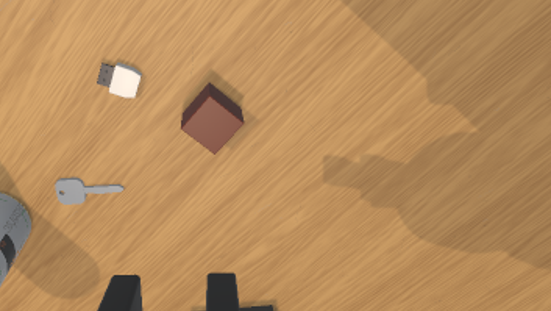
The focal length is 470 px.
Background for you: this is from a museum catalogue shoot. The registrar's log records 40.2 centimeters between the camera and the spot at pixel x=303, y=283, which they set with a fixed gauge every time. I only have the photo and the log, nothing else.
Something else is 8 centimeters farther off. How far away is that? 48.2 centimeters.
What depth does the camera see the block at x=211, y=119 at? 29.5 centimeters.
